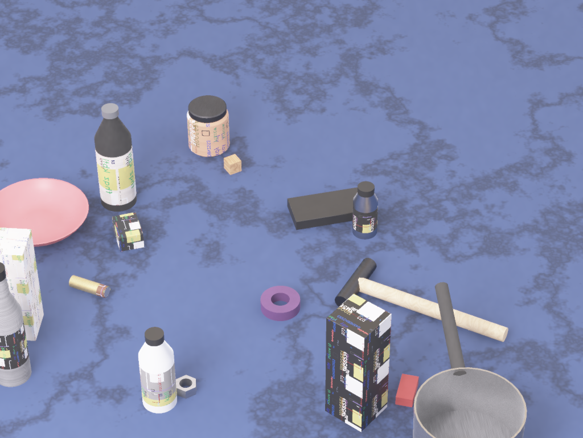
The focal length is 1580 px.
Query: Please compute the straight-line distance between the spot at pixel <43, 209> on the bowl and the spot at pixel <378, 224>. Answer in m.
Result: 0.61
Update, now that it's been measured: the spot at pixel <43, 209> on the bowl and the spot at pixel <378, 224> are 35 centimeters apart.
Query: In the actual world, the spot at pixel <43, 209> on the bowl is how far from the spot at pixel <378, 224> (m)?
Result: 0.35
